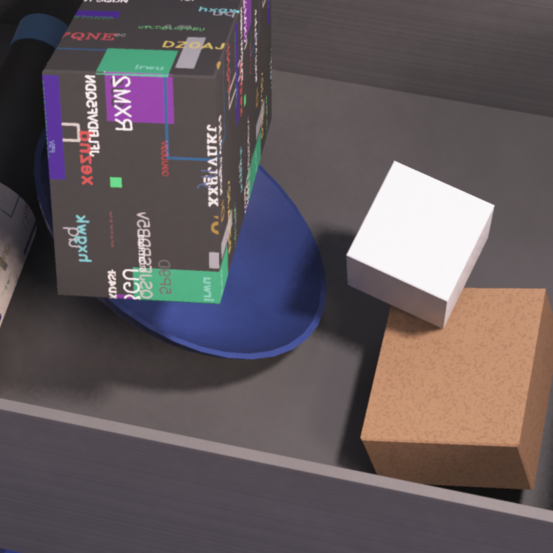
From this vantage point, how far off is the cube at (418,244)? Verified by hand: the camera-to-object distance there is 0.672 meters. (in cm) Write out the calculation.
Distance from the camera: about 67.2 cm (from the question)
There's nothing to calculate: the depth is 67.2 cm.
